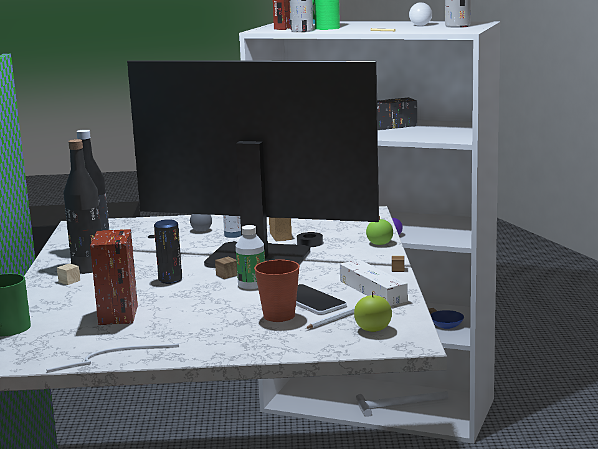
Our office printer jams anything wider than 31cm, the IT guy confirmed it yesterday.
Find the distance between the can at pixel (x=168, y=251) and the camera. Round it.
225cm
